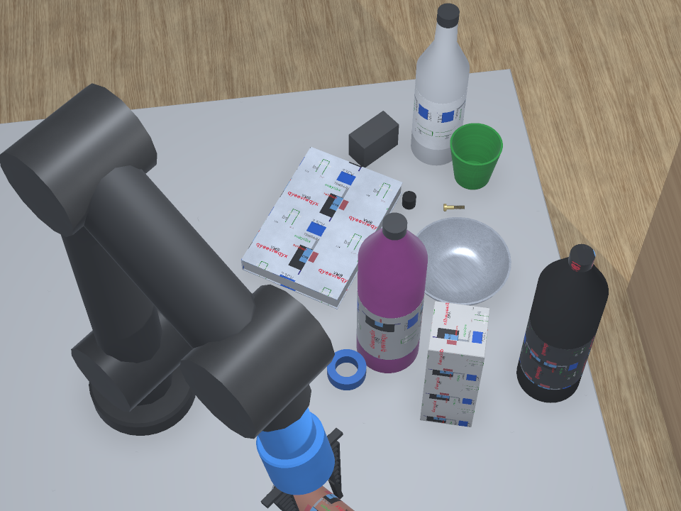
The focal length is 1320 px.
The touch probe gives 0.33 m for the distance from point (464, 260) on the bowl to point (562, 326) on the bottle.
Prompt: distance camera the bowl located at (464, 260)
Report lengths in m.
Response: 1.99

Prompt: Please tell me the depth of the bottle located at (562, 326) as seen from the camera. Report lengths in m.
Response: 1.68

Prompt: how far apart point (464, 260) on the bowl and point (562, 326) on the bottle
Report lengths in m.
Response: 0.33

